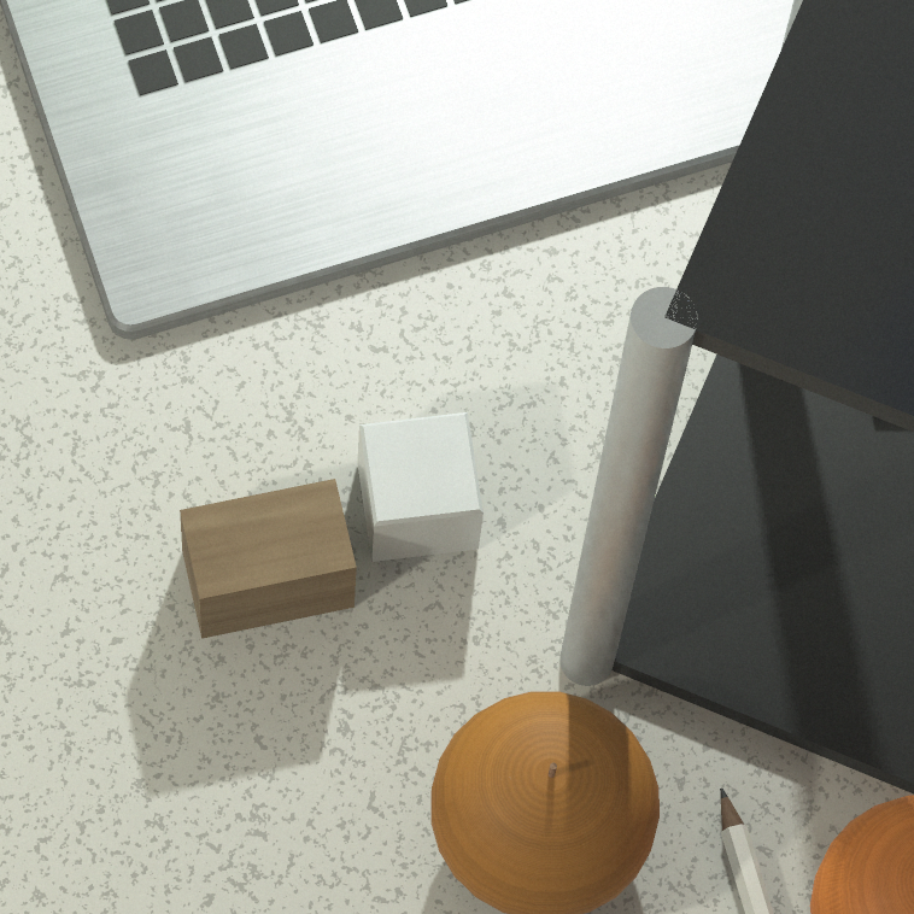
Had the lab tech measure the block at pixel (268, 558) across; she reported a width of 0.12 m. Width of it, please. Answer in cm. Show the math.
Real span ≈ 12.0 cm, as given
There's nothing to calculate: the width is 12.0 cm.
